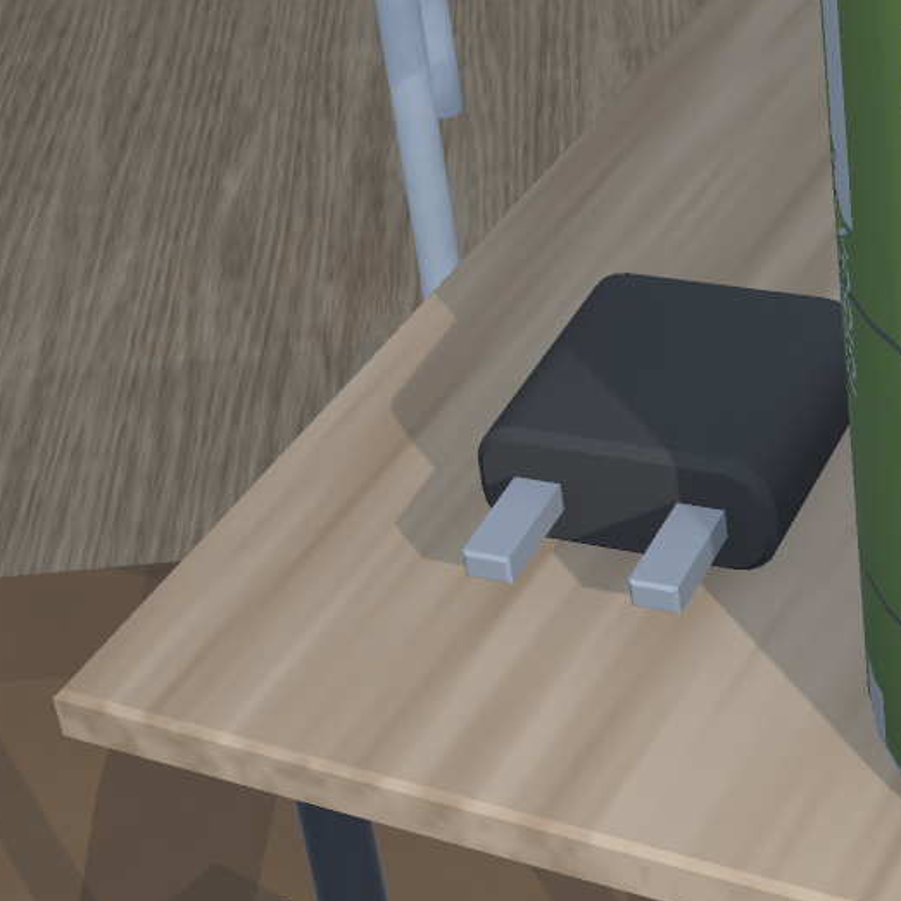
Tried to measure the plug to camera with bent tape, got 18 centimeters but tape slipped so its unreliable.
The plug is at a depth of 35 centimeters.
